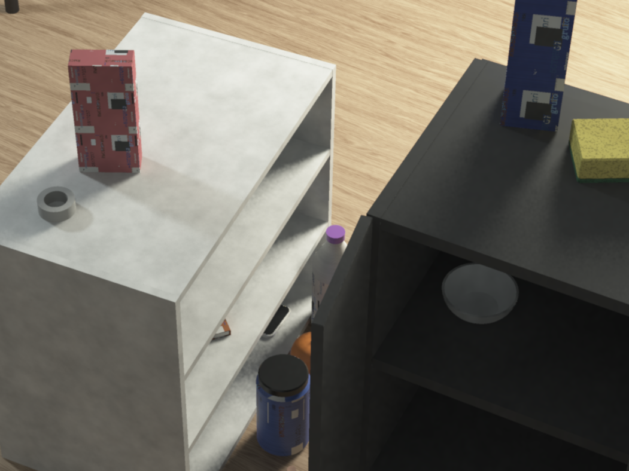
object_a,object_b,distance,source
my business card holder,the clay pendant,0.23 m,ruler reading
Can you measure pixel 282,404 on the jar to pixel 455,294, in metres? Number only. 0.45
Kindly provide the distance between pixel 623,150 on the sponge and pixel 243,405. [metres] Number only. 0.91
